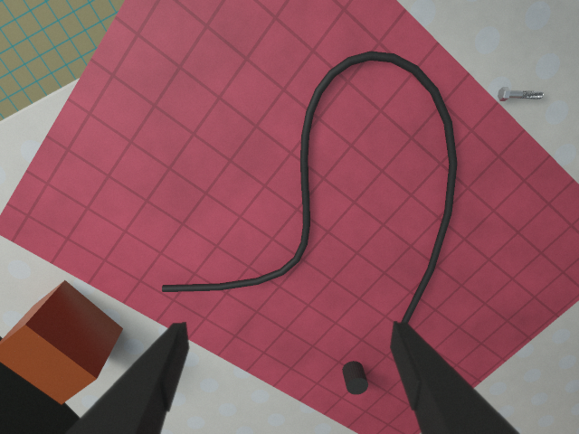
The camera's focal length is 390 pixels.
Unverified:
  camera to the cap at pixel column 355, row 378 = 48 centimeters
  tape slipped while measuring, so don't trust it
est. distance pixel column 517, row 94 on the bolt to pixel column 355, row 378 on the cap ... 28.8 centimeters
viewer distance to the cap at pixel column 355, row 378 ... 38.4 centimeters
